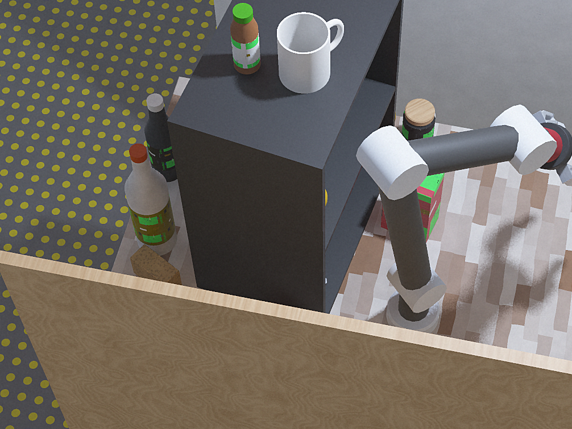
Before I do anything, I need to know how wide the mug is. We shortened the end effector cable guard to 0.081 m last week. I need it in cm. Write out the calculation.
Distance ≈ 198.9 cm
Opposite edges: (277, 46), (330, 58)
Apparent span = √((330 − 277)² + (58 − 46)²) = 54 px
Focal length ≈ 1320 px
Real span = distance × apparent span ÷ focal length = 198.9 × 54 ÷ 1320 = 8.1 cm
